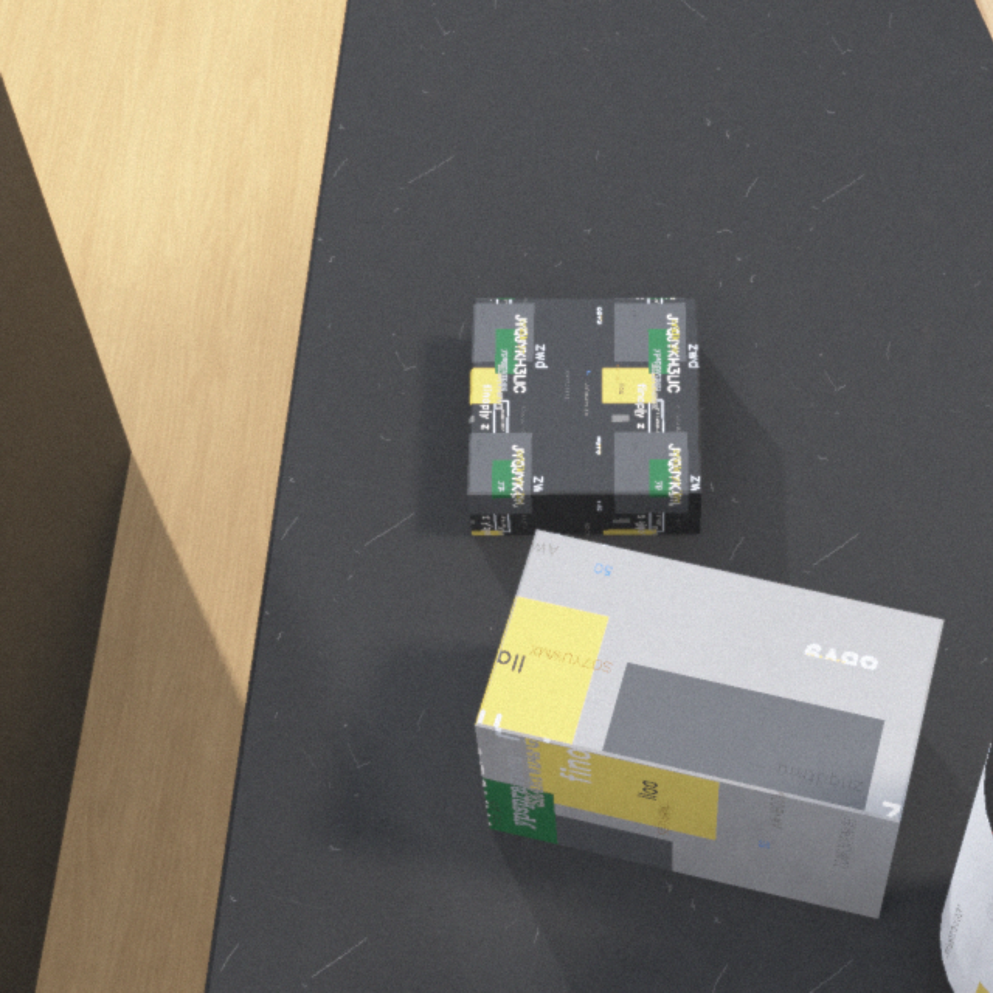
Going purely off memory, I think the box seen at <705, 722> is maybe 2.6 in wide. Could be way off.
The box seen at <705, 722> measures 4.9 in across.
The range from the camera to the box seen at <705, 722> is 29 in.
